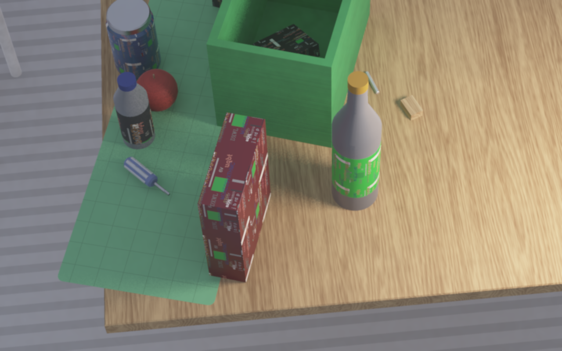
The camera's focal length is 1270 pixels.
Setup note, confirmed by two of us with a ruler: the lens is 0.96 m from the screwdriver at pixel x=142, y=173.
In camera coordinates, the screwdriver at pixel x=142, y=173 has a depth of 0.96 m.
